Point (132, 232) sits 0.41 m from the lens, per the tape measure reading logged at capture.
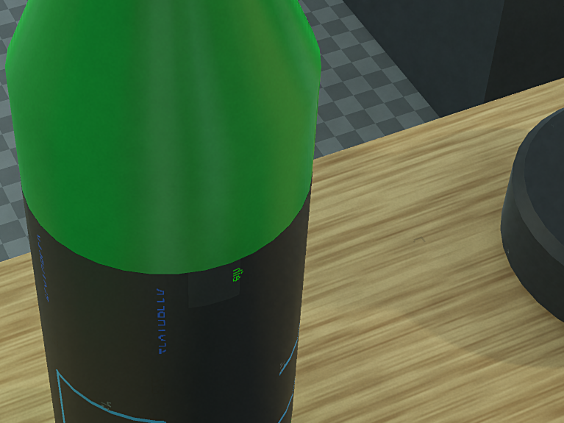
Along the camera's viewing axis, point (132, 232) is 0.41 m out.
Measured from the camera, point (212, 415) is 0.486 m away.
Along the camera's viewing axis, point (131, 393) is 0.473 m out.
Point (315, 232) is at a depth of 0.704 m.
